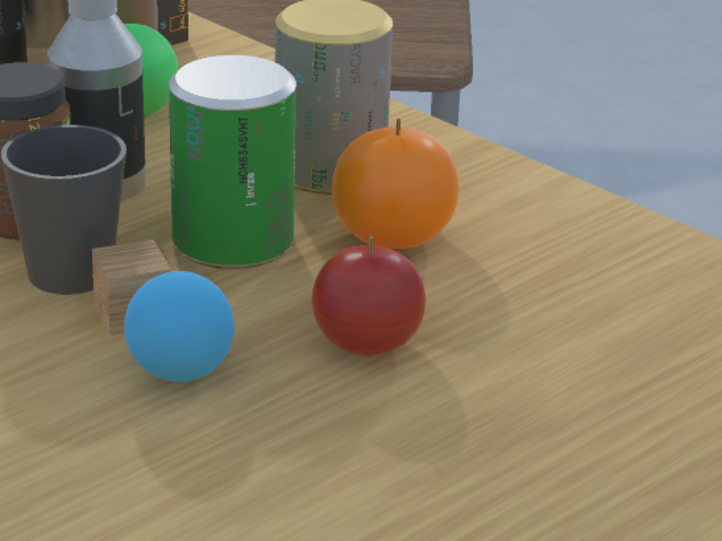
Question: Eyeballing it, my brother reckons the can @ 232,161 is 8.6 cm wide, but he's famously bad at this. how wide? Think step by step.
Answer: Depth ≈ 99.4 cm
Edge pixels: (170, 162), (294, 162)
Apparent size = 294 − 170 = 124 px
Focal length ≈ 1700 px
Physical size = depth × apparent size / focal length = 99.4 × 124 / 1700 = 7.3 cm
